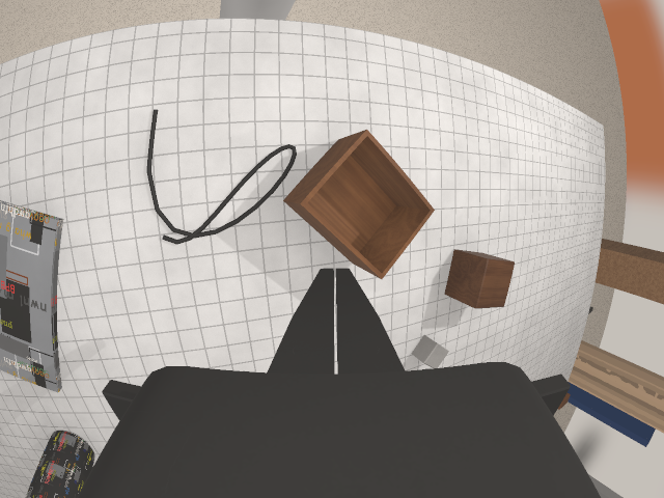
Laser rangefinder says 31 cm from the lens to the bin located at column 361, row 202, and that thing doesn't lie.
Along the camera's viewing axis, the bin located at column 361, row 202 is 31 cm out.
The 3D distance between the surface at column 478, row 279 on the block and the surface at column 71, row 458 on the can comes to 53 cm.
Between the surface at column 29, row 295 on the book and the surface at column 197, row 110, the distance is 24.9 cm.
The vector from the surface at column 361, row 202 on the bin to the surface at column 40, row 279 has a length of 33.8 cm.
